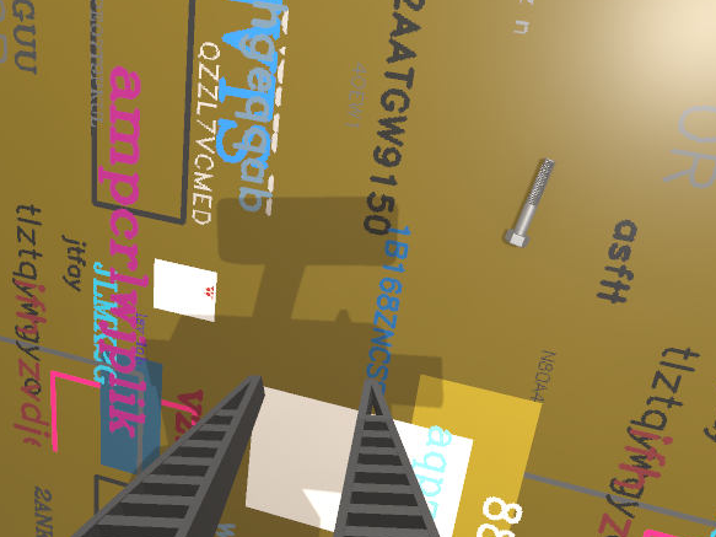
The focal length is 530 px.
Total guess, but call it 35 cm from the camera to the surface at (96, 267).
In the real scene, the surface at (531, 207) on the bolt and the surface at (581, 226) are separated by 2.2 cm, point to point.
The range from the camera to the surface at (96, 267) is 26.4 cm.
